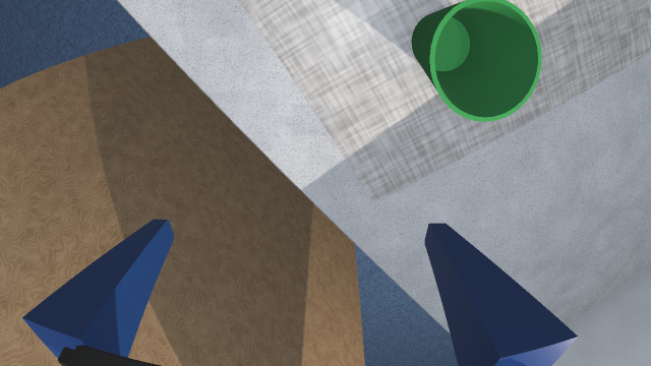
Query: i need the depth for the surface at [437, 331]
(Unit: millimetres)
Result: Somewhere near 1921 millimeters.
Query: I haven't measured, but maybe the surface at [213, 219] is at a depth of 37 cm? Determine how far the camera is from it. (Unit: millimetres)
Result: Maybe 655 millimeters.
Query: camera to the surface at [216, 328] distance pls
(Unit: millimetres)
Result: It's roughly 491 millimeters from the lens.
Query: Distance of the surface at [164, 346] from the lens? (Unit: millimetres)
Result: The depth is 389 millimeters.
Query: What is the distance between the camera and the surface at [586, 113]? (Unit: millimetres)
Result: That's 254 millimeters.
